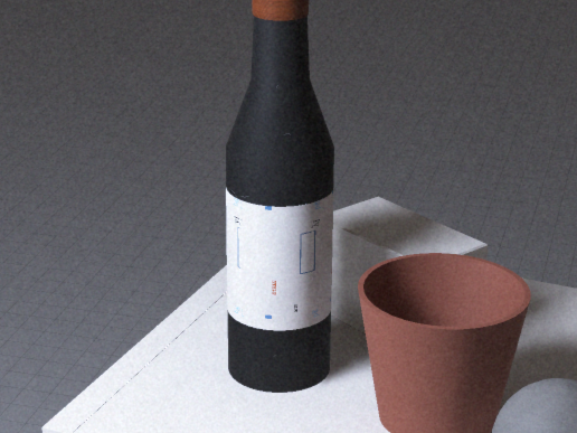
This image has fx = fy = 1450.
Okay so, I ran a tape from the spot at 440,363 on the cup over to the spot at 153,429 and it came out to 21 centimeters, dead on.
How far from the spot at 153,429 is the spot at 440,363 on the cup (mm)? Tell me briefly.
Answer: Straight-line distance, the spot at 440,363 on the cup to the spot at 153,429: 210 millimeters.
